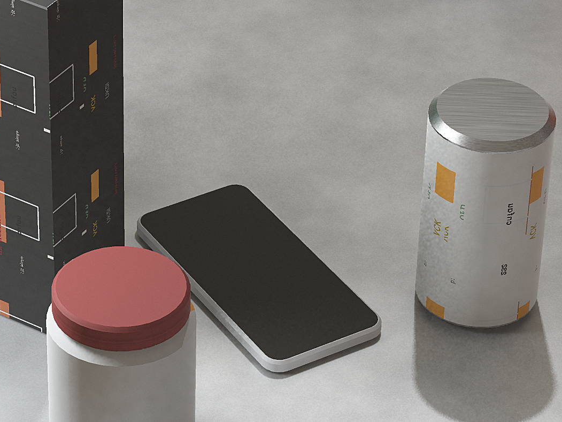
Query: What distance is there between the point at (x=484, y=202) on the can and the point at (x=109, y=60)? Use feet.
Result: 0.7
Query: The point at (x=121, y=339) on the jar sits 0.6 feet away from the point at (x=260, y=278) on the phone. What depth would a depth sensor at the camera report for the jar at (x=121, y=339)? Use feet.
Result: 3.8
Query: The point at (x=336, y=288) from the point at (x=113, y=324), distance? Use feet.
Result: 0.6
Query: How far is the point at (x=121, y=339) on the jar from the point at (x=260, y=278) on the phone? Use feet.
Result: 0.6
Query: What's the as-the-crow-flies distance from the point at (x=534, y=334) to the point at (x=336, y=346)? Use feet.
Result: 0.3
